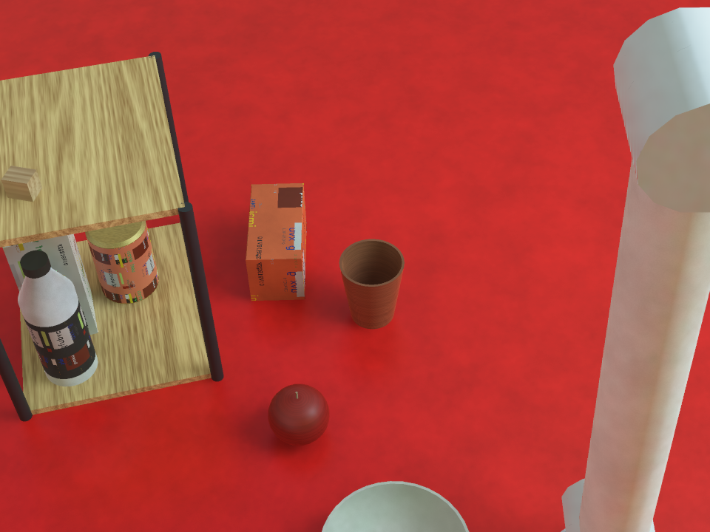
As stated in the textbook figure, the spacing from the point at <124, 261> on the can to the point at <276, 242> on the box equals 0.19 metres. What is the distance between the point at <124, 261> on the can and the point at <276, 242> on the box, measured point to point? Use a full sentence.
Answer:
A string stretched from the point at <124, 261> on the can to the point at <276, 242> on the box would measure 0.19 metres.
